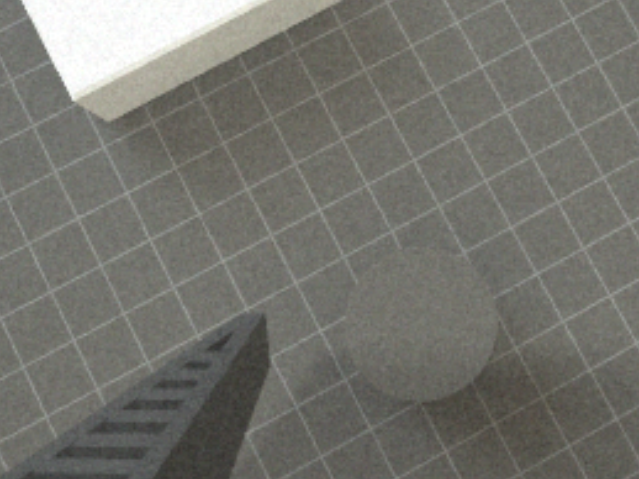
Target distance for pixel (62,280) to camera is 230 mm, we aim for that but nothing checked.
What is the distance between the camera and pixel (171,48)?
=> 286 mm
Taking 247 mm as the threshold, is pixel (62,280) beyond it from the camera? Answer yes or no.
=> yes
